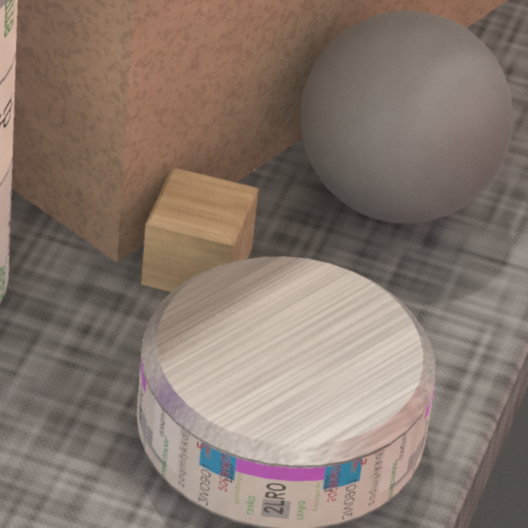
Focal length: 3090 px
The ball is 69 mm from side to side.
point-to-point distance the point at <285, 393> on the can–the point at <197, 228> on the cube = 84 mm
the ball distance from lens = 988 mm
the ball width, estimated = 69 mm
